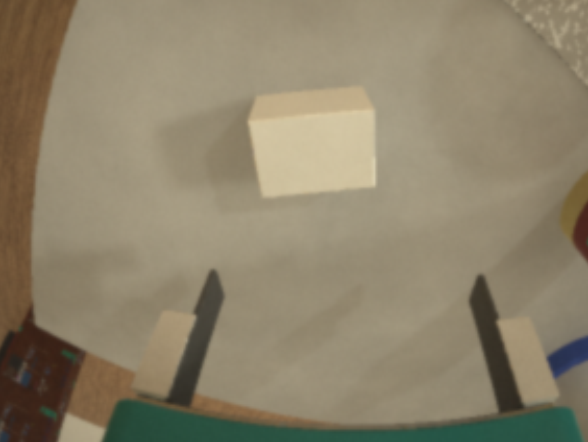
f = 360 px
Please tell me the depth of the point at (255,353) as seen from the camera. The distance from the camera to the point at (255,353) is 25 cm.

No need to estimate: it's 25 cm.

